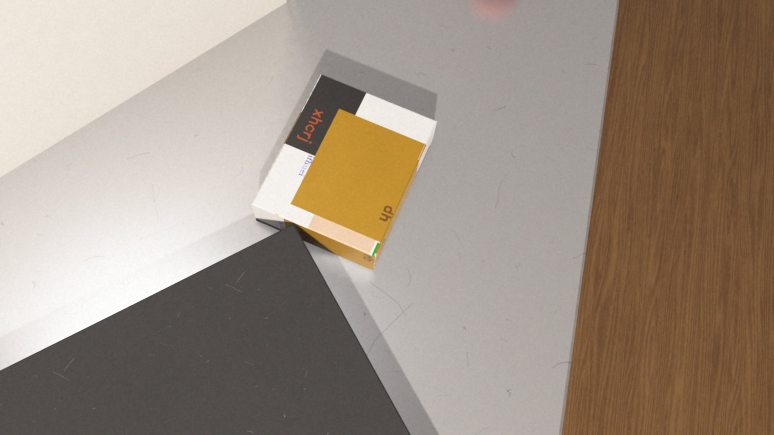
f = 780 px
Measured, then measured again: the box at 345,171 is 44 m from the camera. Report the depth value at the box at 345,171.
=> 44 m can't be right. It looks like about 44.1 cm.
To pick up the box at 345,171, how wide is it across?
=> 7.6 cm or so.
